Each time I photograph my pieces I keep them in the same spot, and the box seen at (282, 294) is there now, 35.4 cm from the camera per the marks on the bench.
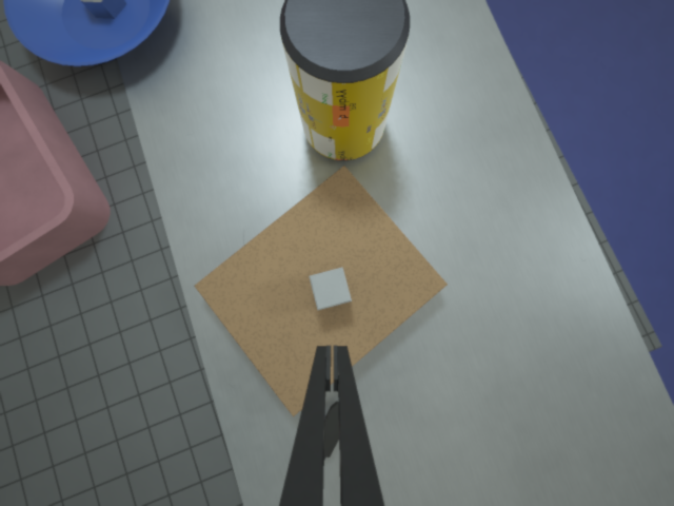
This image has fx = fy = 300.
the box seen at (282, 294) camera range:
35.4 cm
